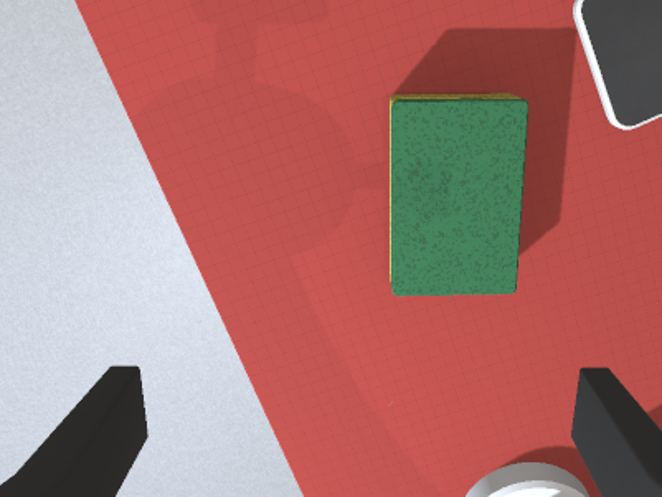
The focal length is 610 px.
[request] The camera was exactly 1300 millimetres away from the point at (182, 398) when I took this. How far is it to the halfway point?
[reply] 650 millimetres.
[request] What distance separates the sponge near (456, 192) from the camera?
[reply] 300 millimetres.
